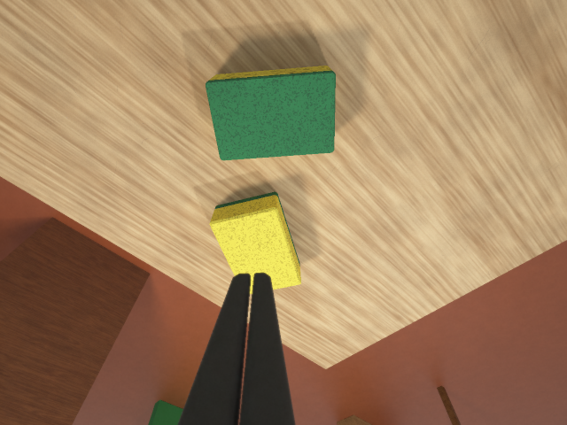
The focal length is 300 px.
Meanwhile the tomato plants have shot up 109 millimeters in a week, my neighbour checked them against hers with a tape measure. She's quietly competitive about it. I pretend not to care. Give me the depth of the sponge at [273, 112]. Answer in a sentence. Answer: In camera coordinates, the sponge at [273, 112] has a depth of 235 millimeters.
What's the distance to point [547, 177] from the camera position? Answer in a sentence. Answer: In camera coordinates, point [547, 177] has a depth of 307 millimeters.
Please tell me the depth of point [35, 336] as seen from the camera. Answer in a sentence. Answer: The distance from the camera to point [35, 336] is 1111 millimeters.
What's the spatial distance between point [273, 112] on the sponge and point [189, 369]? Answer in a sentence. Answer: The straight-line distance between point [273, 112] on the sponge and point [189, 369] is 2367 millimeters.
